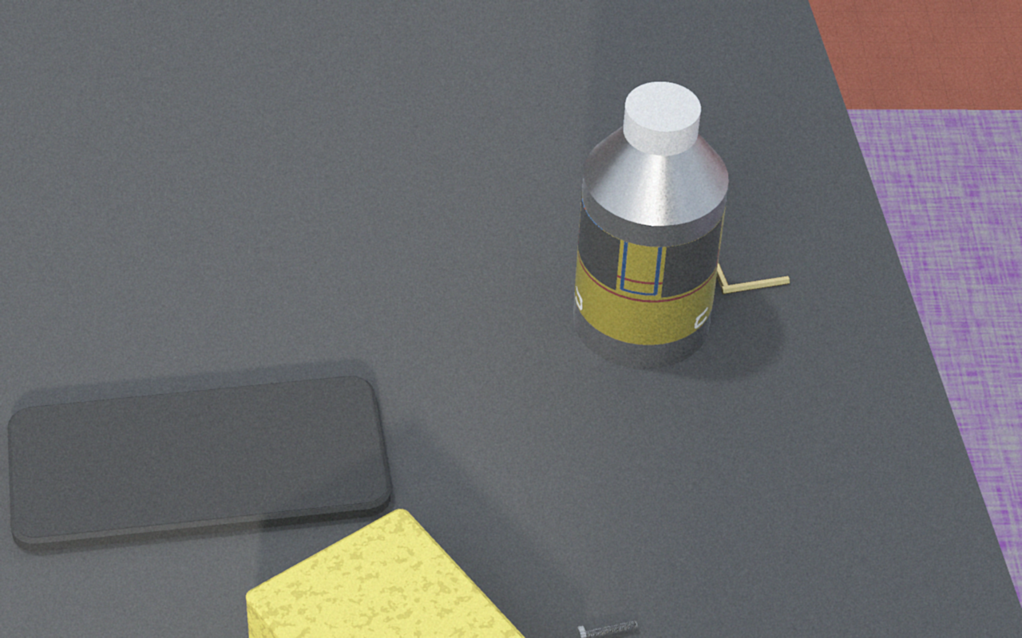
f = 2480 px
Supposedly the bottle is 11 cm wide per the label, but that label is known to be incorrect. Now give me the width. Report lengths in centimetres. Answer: 6
